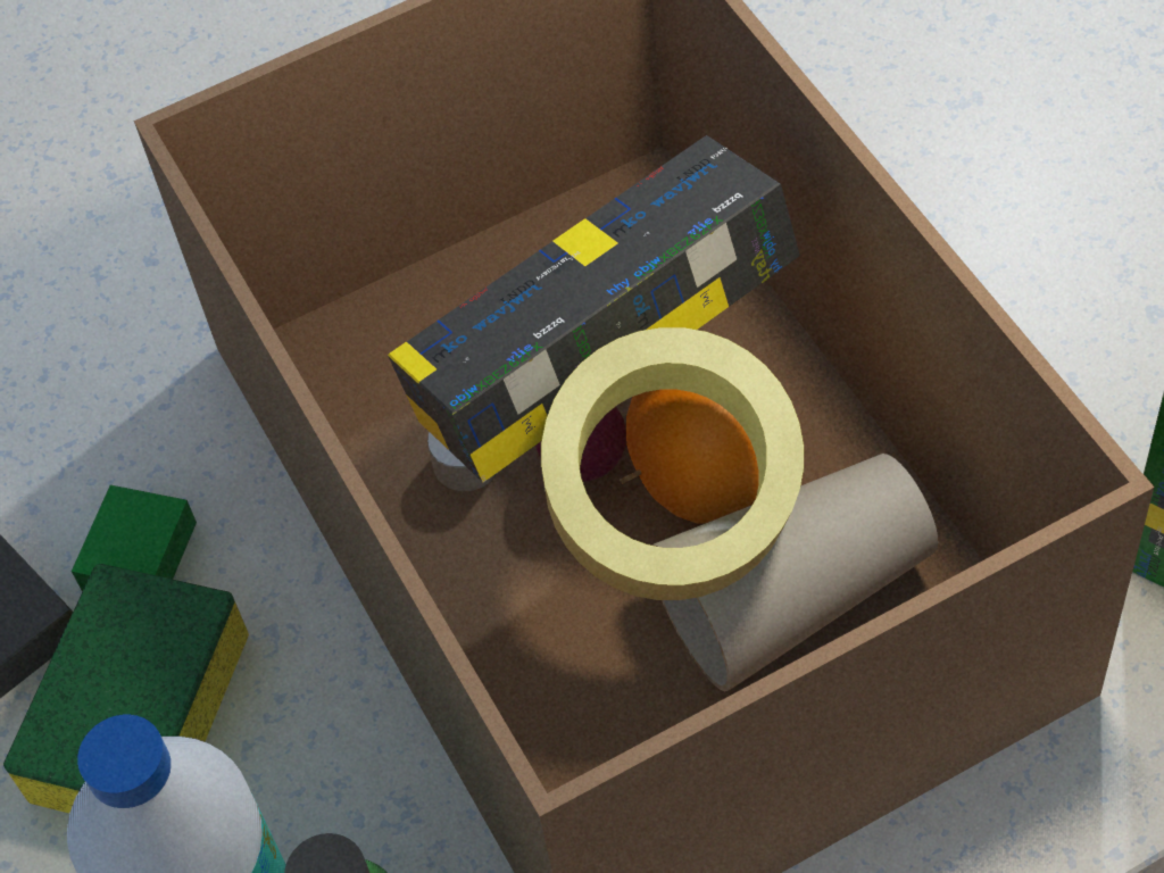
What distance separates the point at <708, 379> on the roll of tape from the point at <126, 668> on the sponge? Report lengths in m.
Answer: The 3D distance between the point at <708, 379> on the roll of tape and the point at <126, 668> on the sponge comes to 0.286 m.
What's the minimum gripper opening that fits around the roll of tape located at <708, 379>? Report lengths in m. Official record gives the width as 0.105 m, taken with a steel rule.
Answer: The true width of the roll of tape located at <708, 379> is 0.105 m.
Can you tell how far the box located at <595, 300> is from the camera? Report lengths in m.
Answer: The camera is separated from the box located at <595, 300> by 0.912 m.
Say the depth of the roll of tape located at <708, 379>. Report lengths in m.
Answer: Measured from the camera, the roll of tape located at <708, 379> is 0.91 m away.
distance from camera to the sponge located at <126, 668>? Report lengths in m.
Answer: The z-distance from the camera to the sponge located at <126, 668> is 0.967 m.
